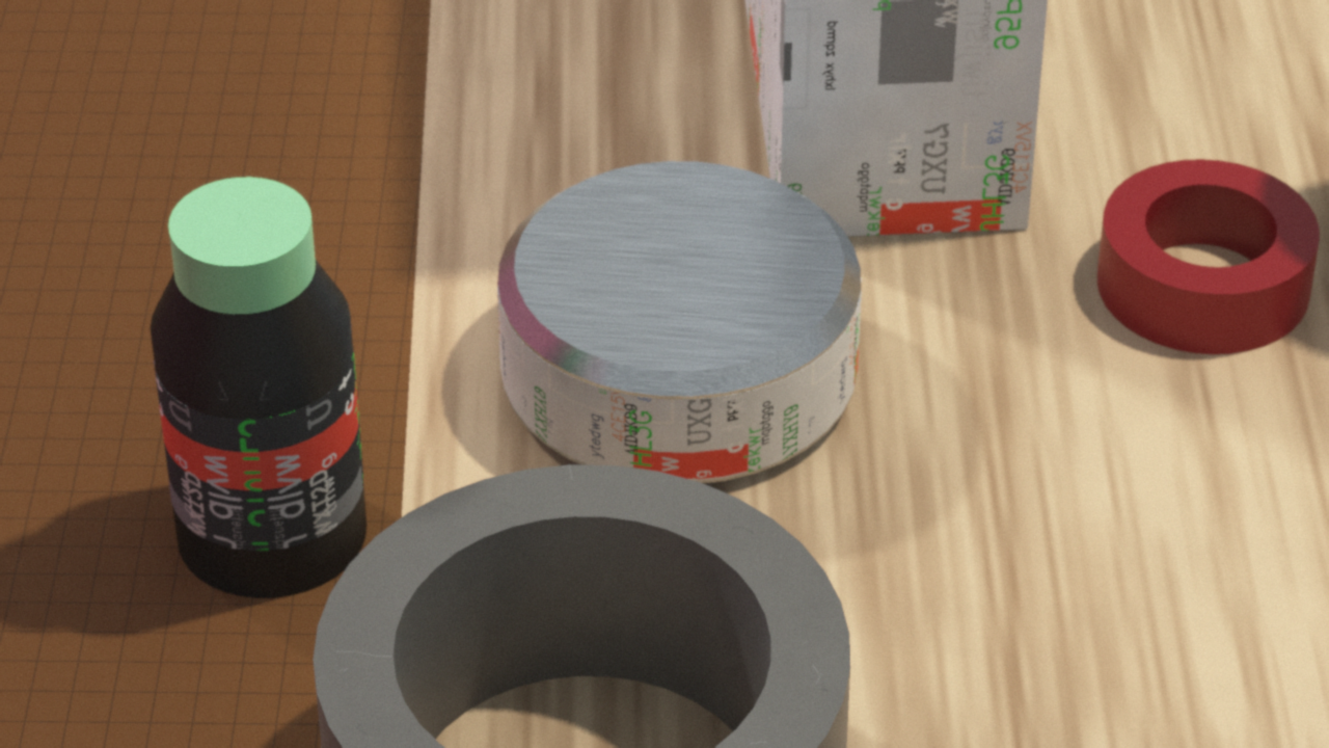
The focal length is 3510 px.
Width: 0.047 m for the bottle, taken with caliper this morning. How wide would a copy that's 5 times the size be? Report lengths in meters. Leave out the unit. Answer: 0.235
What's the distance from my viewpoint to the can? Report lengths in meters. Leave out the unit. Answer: 0.884
